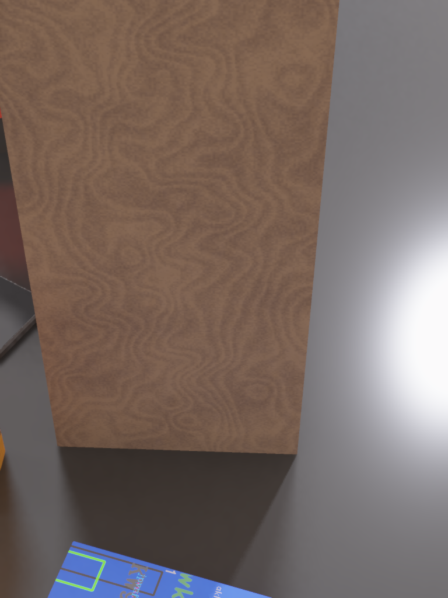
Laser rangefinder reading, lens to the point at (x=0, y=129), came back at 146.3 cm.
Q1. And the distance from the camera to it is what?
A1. The depth is 146.3 cm.

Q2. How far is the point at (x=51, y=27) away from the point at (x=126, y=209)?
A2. 17.8 cm

